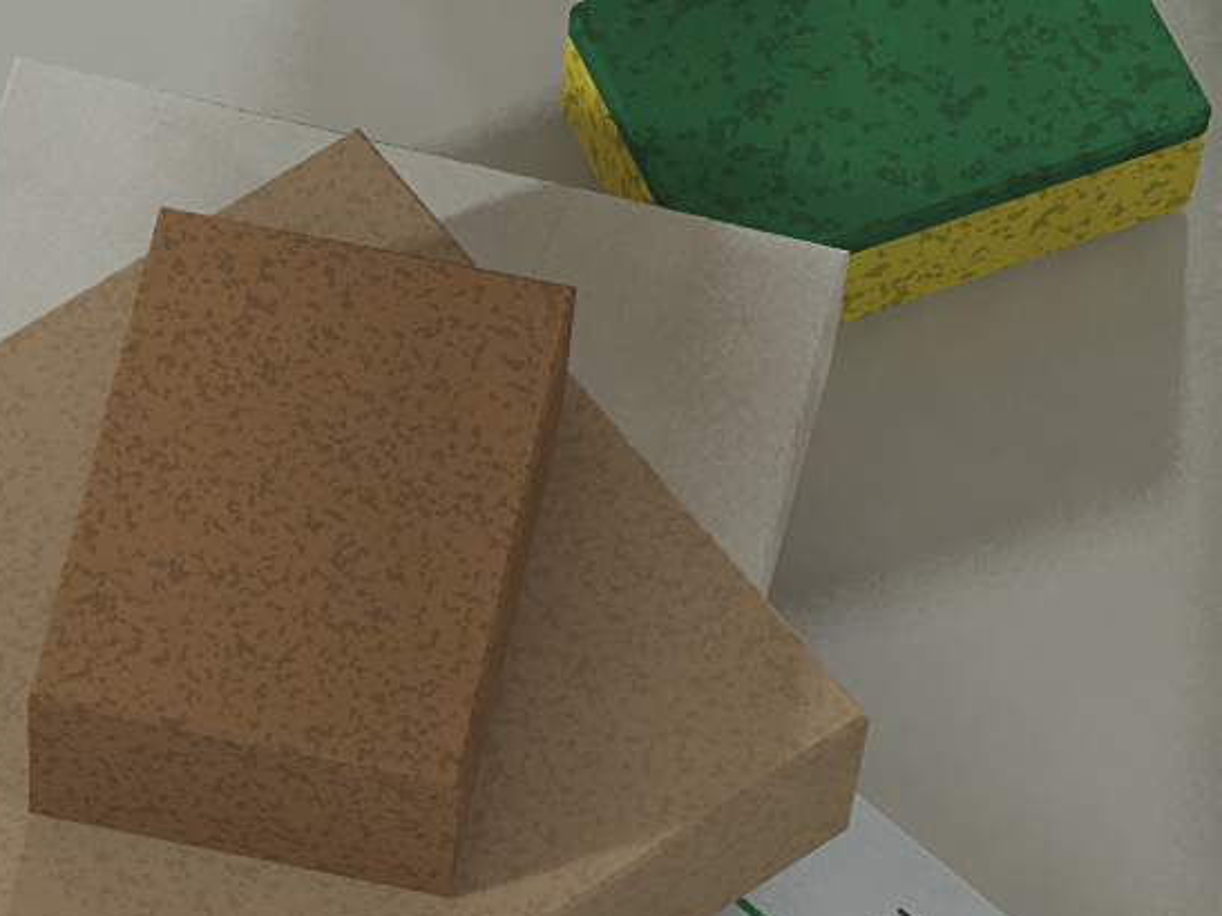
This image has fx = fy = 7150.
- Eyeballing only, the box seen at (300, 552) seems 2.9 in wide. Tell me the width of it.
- Approx. 2.3 in
